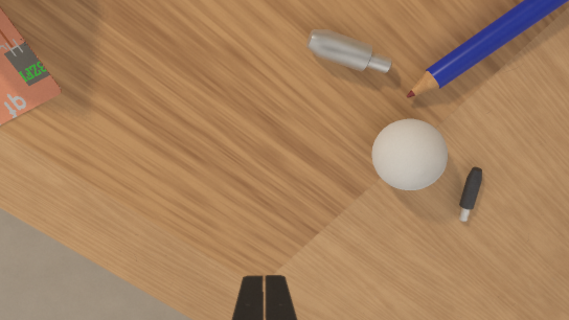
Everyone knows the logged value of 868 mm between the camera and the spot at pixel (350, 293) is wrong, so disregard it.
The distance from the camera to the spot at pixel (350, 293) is 305 mm.
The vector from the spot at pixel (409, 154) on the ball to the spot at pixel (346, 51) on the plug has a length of 61 mm.
